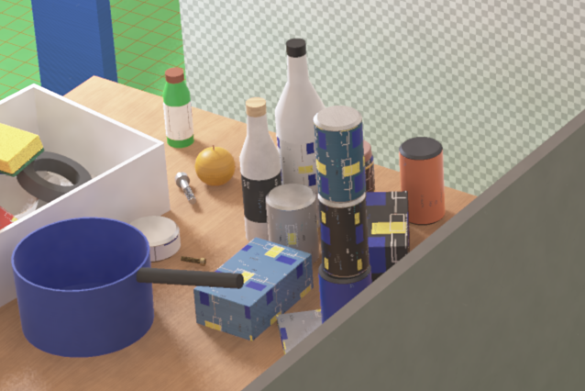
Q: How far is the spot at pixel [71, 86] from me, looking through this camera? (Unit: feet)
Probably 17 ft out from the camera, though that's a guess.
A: About 20.9 ft
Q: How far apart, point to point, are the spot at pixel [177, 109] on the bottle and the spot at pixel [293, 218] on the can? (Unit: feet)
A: About 1.4 ft
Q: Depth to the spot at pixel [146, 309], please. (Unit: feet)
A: About 13.7 ft
